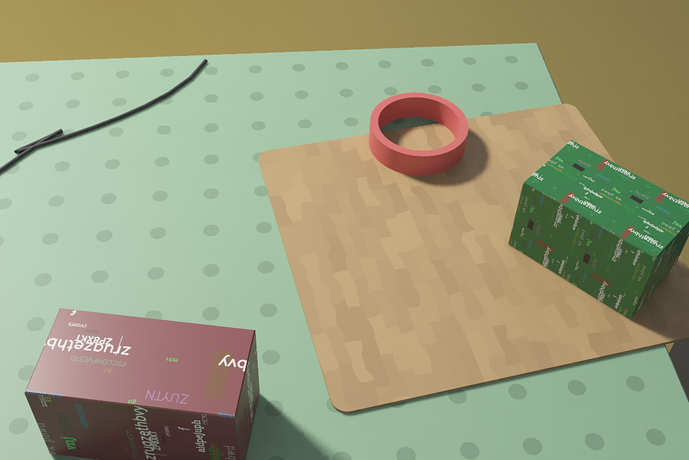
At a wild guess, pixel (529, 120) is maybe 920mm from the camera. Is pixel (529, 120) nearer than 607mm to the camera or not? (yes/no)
no
